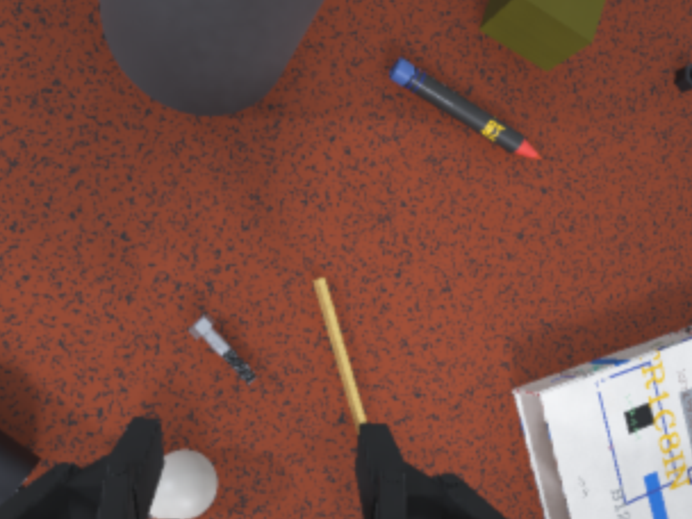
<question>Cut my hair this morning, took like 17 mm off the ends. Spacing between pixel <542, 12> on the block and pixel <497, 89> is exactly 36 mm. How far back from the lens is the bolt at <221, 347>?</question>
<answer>about 212 mm</answer>
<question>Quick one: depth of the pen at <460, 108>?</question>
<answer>about 275 mm</answer>
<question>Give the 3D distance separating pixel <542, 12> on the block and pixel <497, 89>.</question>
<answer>36 mm</answer>
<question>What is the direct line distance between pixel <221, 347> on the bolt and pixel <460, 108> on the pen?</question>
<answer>about 160 mm</answer>
